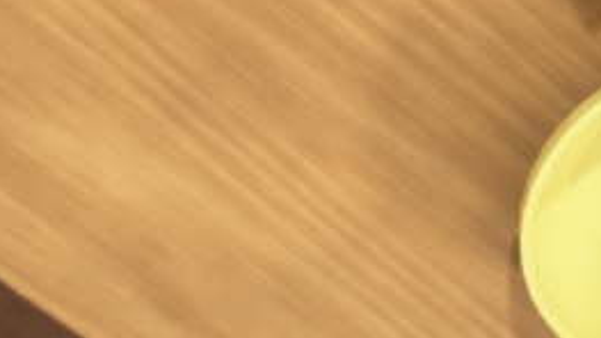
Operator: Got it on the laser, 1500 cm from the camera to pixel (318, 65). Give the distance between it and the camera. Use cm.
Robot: It looks closer to 39.7 cm, so I'd double-check that 1500 cm.
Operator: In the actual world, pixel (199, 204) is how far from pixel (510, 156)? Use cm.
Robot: 11.3 cm
